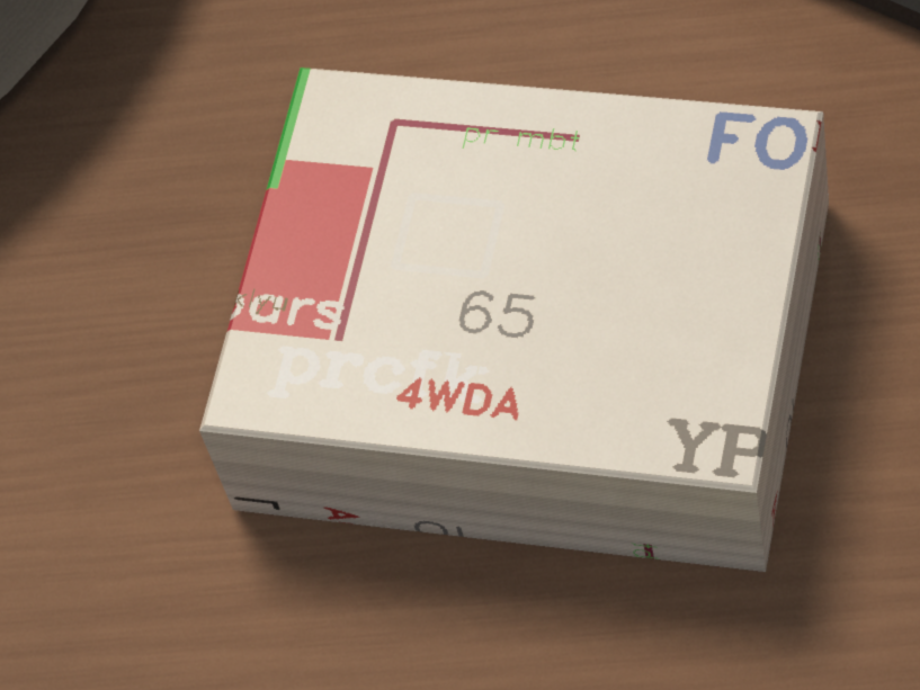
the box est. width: 3.6 in
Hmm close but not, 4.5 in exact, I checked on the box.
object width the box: 4.5 in
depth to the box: 23.9 in
